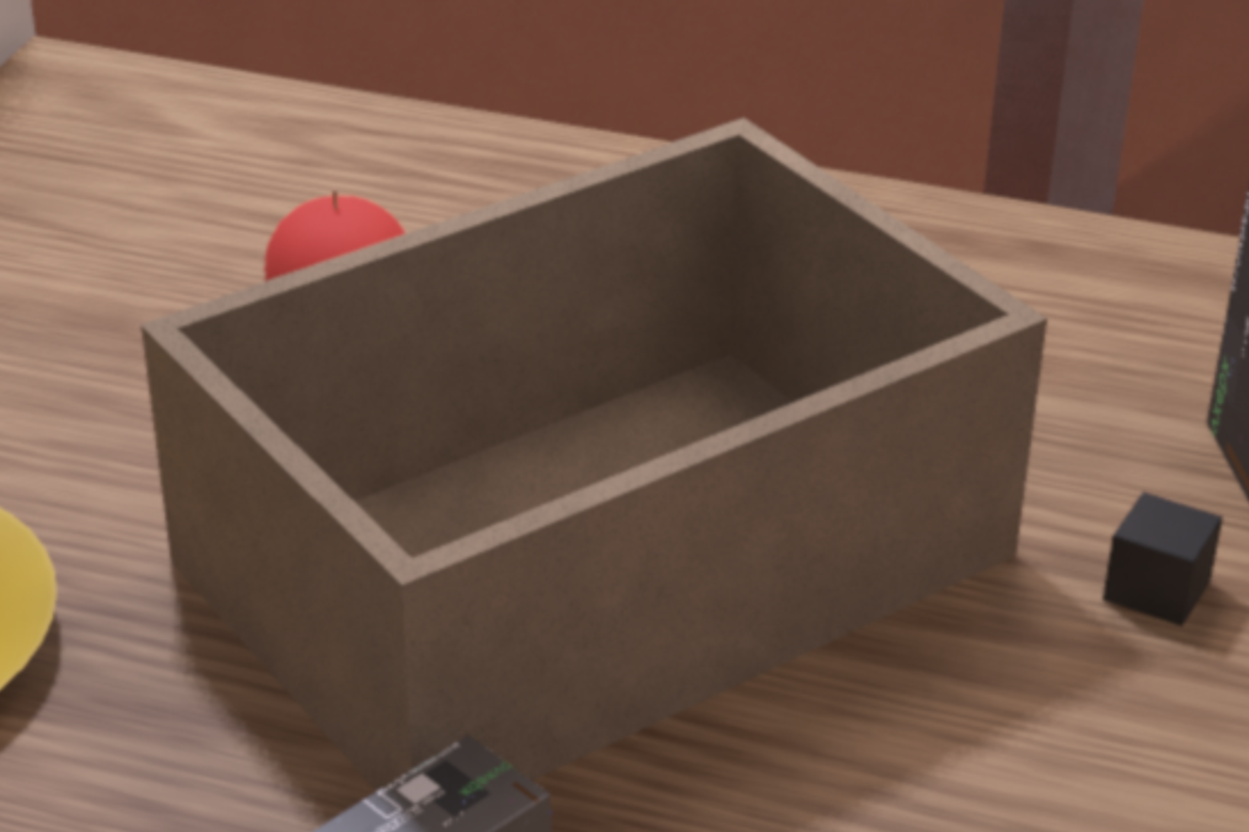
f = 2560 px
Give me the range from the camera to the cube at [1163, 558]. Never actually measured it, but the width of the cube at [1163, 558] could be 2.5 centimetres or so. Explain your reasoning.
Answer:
Real size: about 4.4 cm
Endpoints: (1113, 543), (1211, 574)
Apparent size = sqrt((1211 - 1113)^2 + (574 - 543)^2) = 103 px
Depth = focal length * real size / apparent size = 2560 * 4.4 / 103 = 109.4 cm
